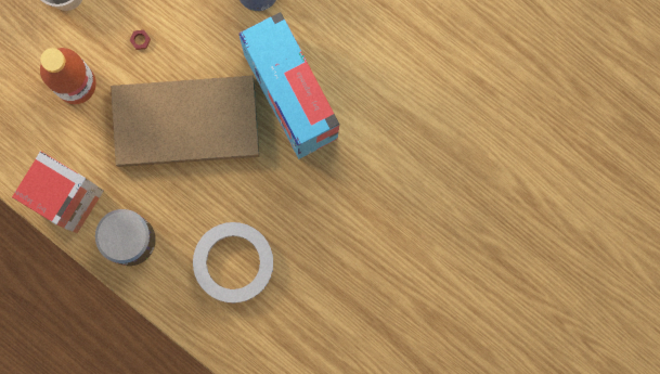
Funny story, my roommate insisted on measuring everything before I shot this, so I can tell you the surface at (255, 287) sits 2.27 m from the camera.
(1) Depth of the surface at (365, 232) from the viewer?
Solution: around 2.3 m
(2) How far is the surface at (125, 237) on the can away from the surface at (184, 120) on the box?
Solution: around 0.18 m
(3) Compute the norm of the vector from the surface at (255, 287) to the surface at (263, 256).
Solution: around 0.04 m
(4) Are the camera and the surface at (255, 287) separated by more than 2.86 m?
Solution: nope
